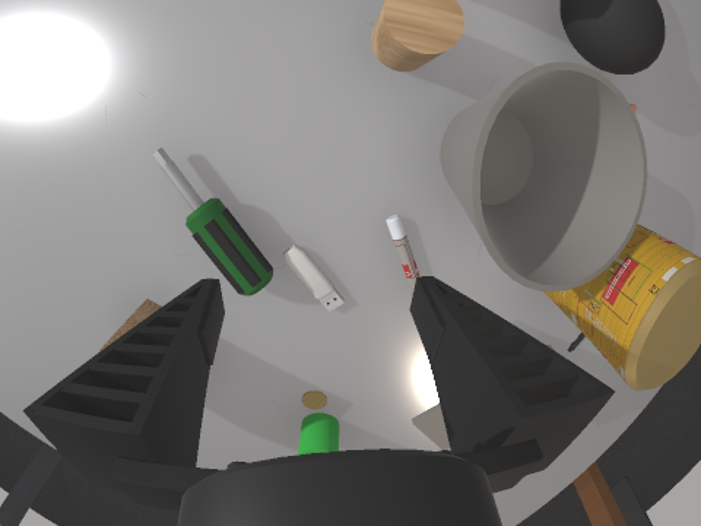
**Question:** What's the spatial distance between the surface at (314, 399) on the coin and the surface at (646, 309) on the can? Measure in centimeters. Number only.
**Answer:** 22.9

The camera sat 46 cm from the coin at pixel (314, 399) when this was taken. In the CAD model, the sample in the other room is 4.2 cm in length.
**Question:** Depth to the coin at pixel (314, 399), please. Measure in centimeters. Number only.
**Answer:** 46

